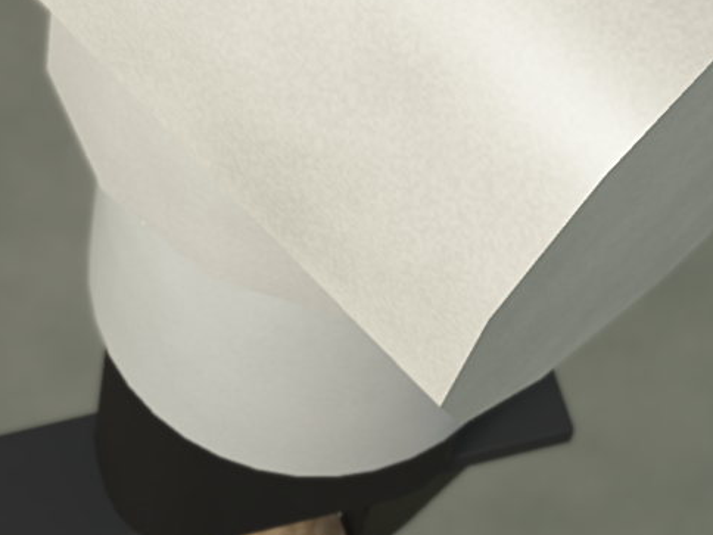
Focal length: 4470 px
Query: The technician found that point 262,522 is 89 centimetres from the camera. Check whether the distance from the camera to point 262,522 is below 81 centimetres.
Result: nope
